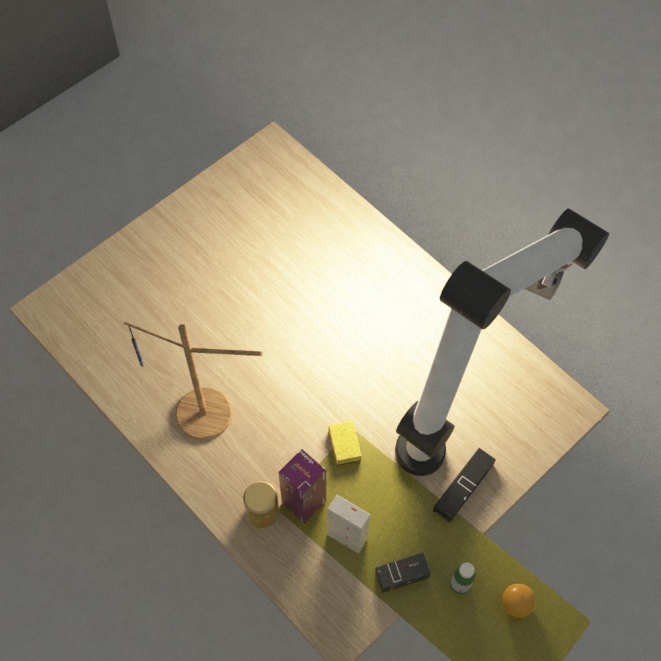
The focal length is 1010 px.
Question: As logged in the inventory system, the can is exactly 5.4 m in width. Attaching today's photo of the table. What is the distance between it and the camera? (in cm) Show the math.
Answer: 5.4 m can't be right, so I'll go by the picture.
True size ≈ 7.1 cm
Edges: (245, 506), (277, 502)
Apparent size = sqrt((277 - 245)^2 + (506 - 502)^2) = 32 px
Distance = focal length * true size / apparent size = 1010 * 7.1 / 32 = 224.1 cm
